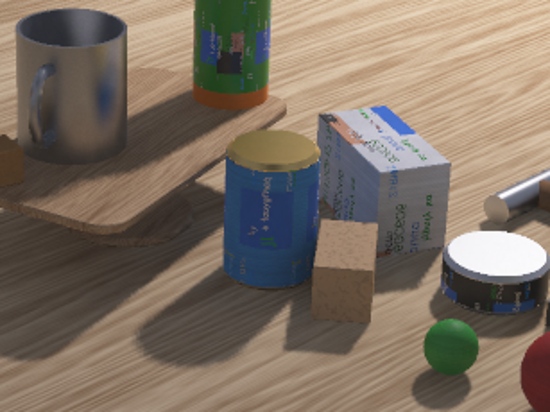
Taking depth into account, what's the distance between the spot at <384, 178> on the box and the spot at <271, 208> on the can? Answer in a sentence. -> As the crow flies, the spot at <384, 178> on the box to the spot at <271, 208> on the can is 11 cm.
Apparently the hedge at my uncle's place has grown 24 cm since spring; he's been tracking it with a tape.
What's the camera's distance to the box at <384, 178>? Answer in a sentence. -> The box at <384, 178> is at a depth of 155 cm.
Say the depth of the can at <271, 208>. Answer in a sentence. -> Relative to the camera, the can at <271, 208> sits at a depth of 149 cm.
